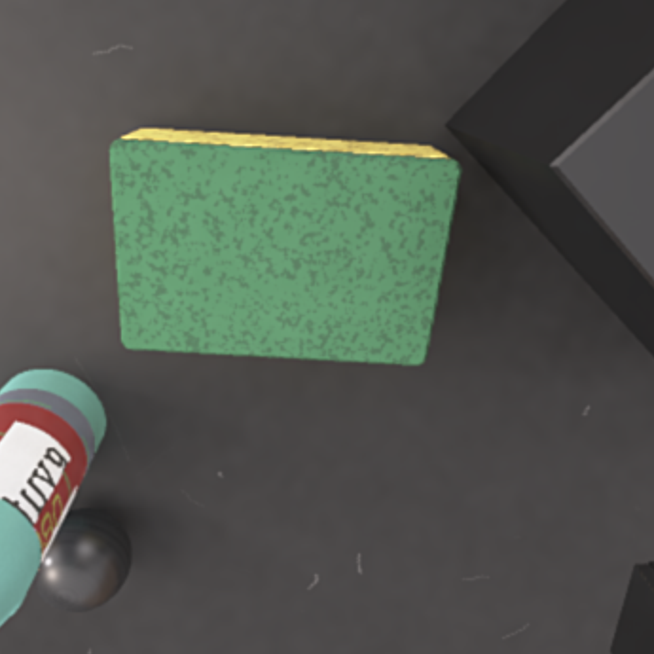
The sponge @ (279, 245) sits 172 mm from the camera.
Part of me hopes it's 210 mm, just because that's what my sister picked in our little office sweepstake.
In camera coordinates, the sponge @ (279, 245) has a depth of 172 mm.
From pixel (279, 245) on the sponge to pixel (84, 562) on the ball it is 141 mm.
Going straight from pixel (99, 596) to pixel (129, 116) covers 173 mm.
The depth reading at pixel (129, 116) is 187 mm.
